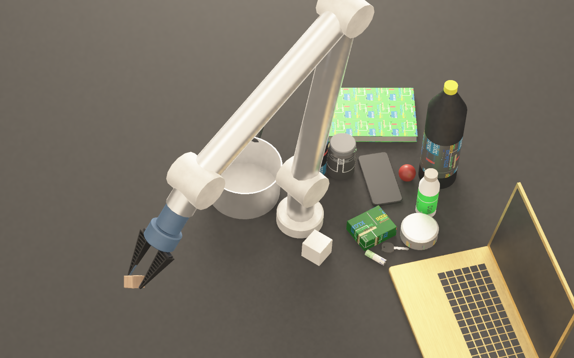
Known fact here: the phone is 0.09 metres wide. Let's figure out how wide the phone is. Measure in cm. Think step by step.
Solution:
Real size = 9.0 cm (given)
So the width is 9.0 cm.
